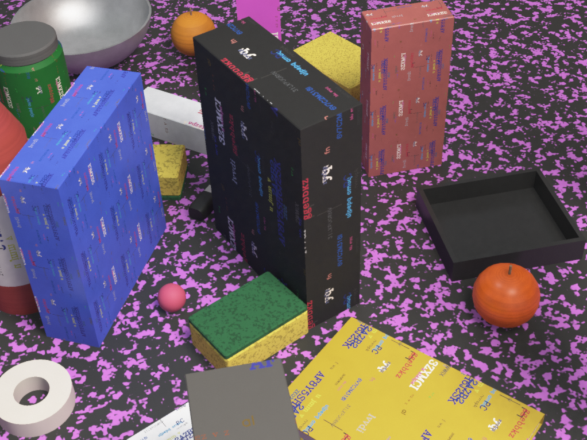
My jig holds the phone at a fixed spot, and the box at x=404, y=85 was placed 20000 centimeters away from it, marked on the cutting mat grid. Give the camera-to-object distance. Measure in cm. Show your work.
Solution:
20000 centimeters can't be right, so I'll go by the picture.
Real span ~ 9.1 cm
Opposite edges: (360, 87), (447, 88)
Apparent span = sqrt((447 - 360)**2 + (88 - 87)**2) = 87 px
Focal length ~ 950 px
Depth = focal length * real span / apparent span = 950 * 9.1 / 87 = 99.4 cm
